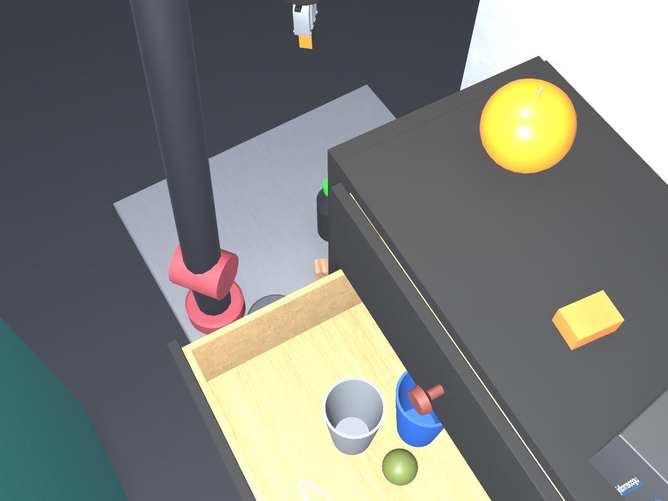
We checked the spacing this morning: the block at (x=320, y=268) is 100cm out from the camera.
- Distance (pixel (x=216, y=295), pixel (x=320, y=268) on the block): 18.4cm.
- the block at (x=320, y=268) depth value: 100cm.
